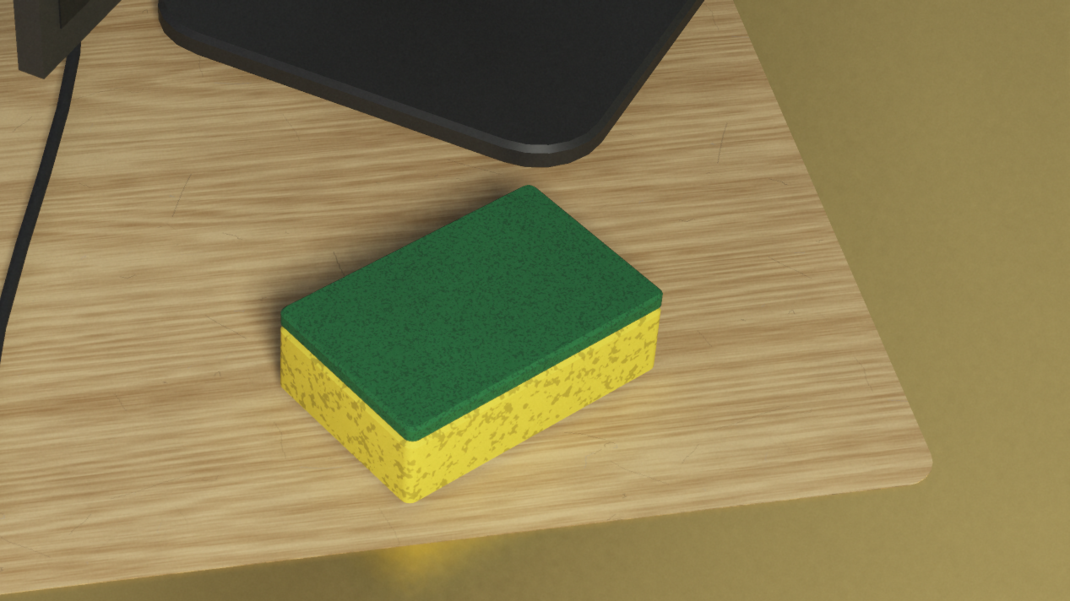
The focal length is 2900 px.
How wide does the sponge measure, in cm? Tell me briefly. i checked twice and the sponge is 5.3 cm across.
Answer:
5.3 cm wide.
